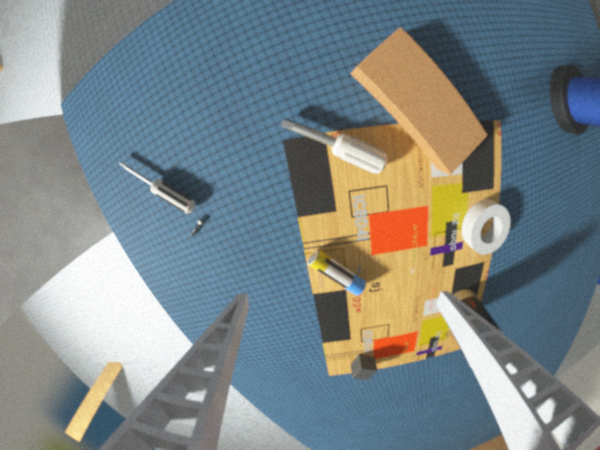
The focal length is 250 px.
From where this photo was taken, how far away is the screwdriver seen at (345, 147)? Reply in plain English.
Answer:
The distance between the lens and the screwdriver seen at (345, 147) is 19.7cm.
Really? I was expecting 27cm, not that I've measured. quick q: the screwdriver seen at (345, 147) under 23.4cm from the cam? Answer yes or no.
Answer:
yes
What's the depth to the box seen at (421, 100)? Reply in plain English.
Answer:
The range from the camera to the box seen at (421, 100) is 17cm.
